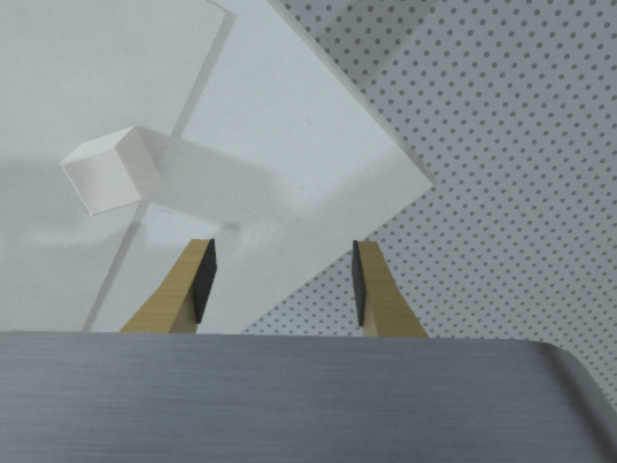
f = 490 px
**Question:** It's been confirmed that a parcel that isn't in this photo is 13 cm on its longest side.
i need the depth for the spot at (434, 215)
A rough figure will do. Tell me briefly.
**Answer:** Estimated at 104 cm.

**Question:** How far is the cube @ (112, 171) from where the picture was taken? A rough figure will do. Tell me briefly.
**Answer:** 22 cm.

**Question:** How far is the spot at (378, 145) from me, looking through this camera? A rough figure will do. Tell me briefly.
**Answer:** Around 25 cm.

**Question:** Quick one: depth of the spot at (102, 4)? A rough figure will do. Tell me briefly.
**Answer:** About 21 cm from the camera.

